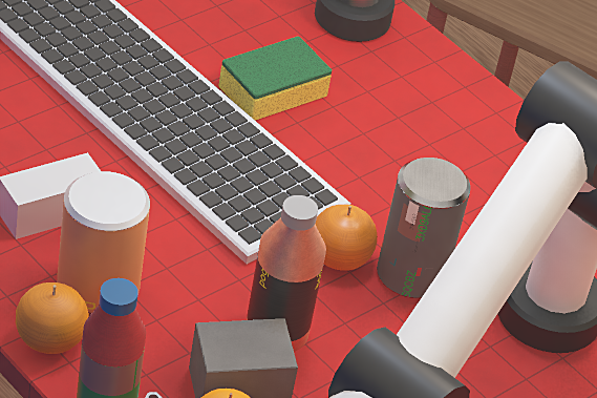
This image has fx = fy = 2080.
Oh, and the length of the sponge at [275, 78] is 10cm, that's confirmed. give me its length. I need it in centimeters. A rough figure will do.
10cm
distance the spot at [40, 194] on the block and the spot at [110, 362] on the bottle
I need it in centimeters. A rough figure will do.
approximately 25cm
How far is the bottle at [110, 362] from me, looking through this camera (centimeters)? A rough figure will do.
approximately 162cm
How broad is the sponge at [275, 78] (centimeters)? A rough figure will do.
approximately 7cm
